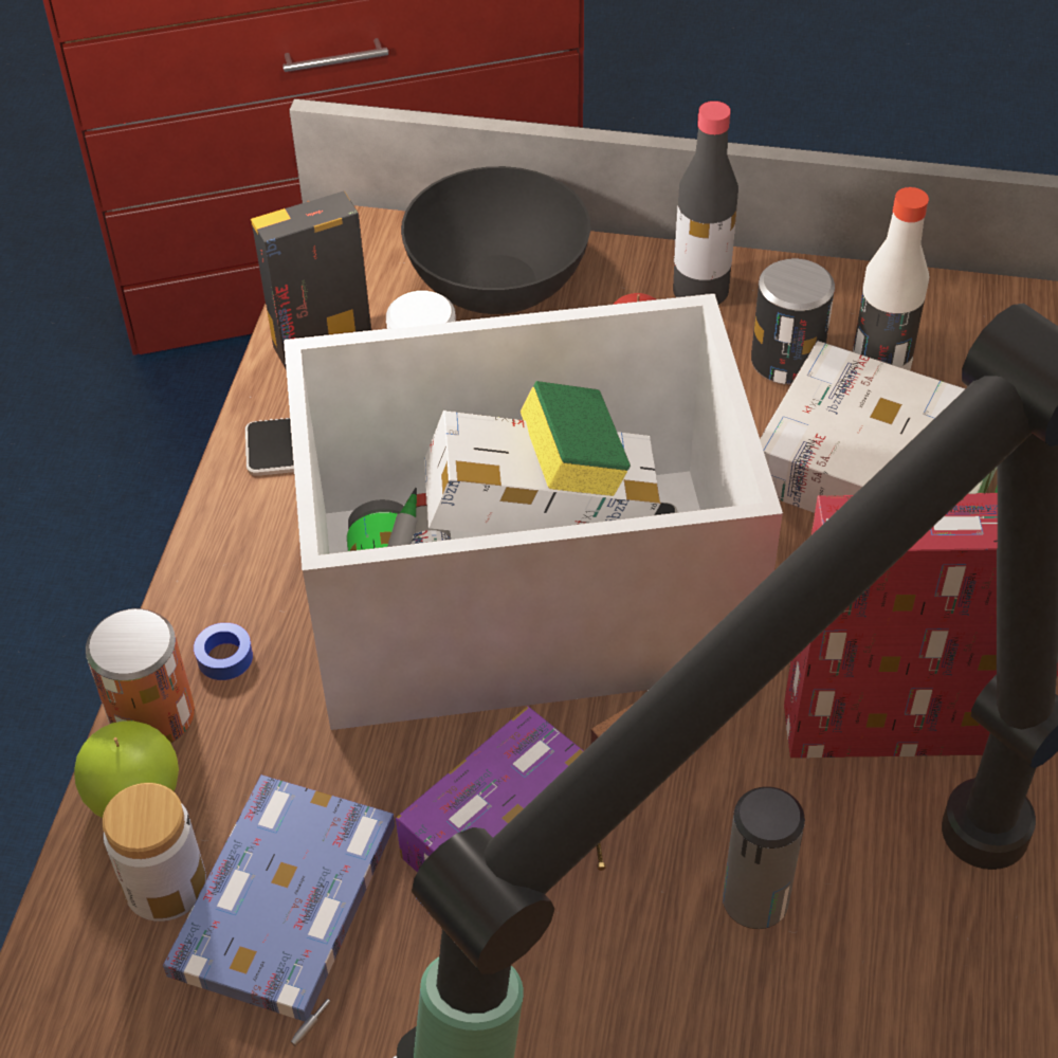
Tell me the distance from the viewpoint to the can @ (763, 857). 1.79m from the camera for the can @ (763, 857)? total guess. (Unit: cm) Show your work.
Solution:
True size ~ 5.1 cm
Endpoints: (729, 851), (795, 863)
Apparent size = sqrt((795 - 729)**2 + (863 - 851)**2) = 67 px
Focal length ~ 1790 px
Distance from the camera = focal length * true size / apparent size = 1790 * 5.1 / 67 = 136.3 cm
